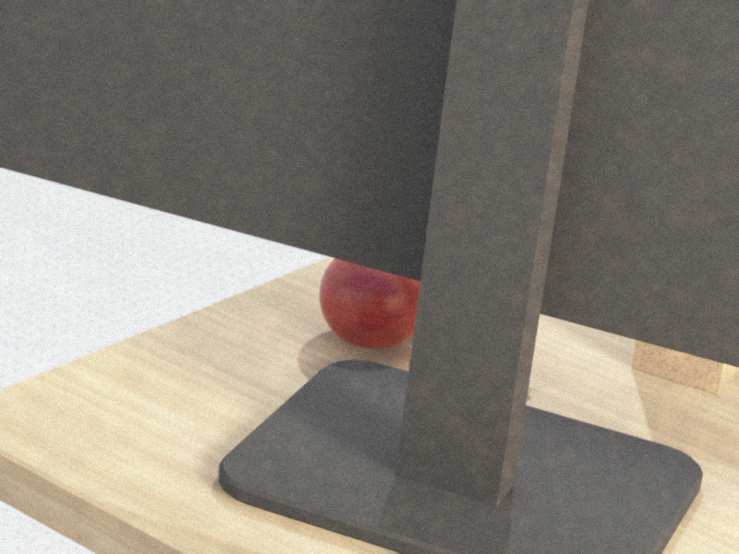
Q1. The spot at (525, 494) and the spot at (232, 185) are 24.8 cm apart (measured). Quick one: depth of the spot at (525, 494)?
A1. 119.2 cm

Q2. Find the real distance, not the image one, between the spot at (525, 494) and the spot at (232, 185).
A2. 24.8 cm

